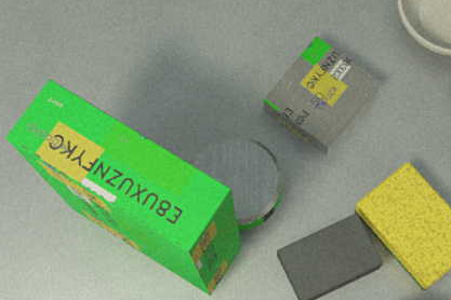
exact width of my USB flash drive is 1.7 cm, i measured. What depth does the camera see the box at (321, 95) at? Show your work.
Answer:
Actual size ≈ 8.1 cm
Edges: (288, 69), (354, 120)
Apparent size = √((354 - 288)² + (120 - 69)²) = 83 px
Focal length ≈ 880 px
Depth = focal length · actual size / apparent size = 880 · 8.1 / 83 = 85.9 cm
